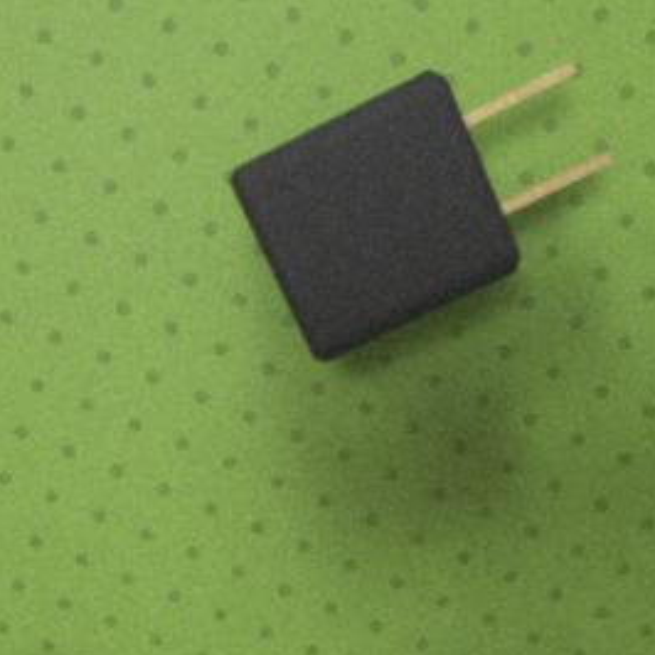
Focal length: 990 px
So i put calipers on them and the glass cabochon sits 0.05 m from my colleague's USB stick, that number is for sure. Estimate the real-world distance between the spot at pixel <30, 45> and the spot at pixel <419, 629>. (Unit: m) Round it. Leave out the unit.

0.11

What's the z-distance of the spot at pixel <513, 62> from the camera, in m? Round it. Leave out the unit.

0.15

